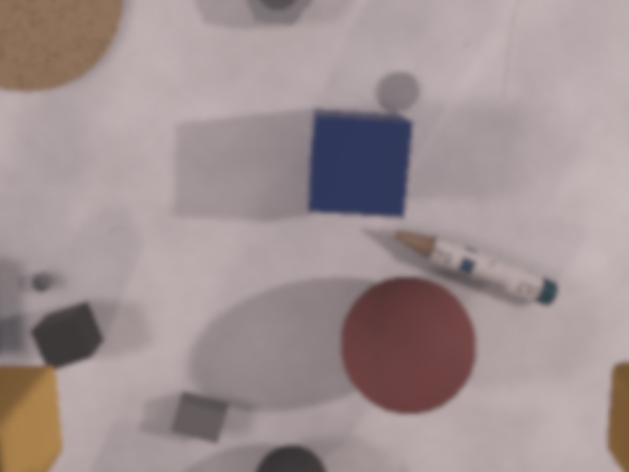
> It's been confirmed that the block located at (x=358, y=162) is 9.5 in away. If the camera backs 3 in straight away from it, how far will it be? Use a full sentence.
It works out to 12.5 in.
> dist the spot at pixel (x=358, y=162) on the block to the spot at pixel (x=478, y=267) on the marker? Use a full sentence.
The Euclidean distance from the spot at pixel (x=358, y=162) on the block to the spot at pixel (x=478, y=267) on the marker measures 2.6 in.
